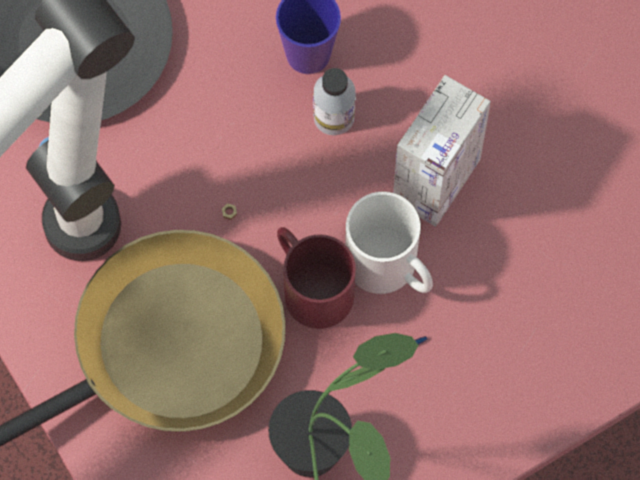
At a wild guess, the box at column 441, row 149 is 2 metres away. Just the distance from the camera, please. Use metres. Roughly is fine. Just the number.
2.7
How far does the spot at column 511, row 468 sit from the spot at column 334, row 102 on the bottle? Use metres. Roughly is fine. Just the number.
0.5
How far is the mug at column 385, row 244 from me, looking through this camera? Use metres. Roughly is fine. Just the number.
2.8
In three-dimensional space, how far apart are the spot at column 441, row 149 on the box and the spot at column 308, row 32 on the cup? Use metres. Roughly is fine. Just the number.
0.3
